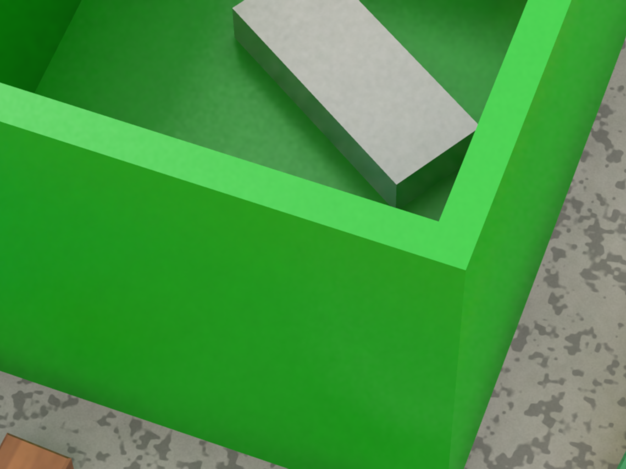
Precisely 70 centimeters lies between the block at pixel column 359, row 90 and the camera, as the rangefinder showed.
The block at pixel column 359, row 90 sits 70 centimeters from the camera.
